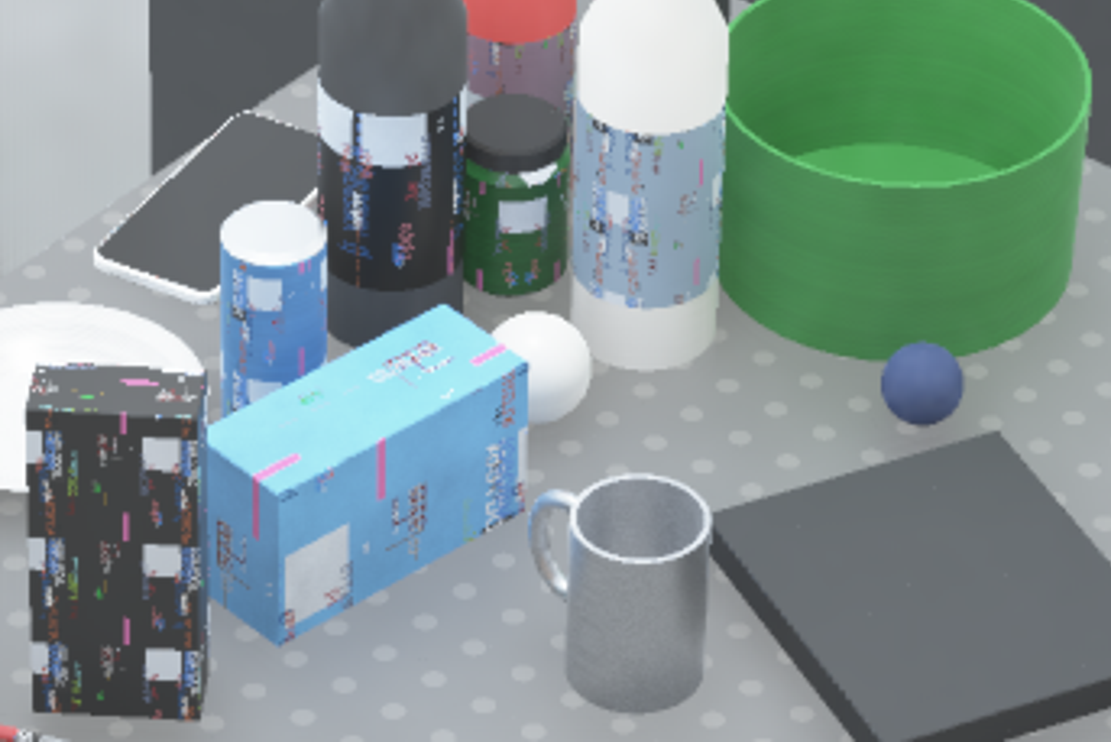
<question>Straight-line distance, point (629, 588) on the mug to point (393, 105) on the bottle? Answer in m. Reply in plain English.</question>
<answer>Roughly 0.32m in a straight line.</answer>
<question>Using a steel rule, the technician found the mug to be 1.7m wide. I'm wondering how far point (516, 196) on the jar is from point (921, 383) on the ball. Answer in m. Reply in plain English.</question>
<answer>I'd say 0.24m.</answer>
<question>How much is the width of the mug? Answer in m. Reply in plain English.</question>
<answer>About 0.08m, going by the photo. Is 1.7m a typo?</answer>
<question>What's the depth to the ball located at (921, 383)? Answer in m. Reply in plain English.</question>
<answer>About 3.37m.</answer>
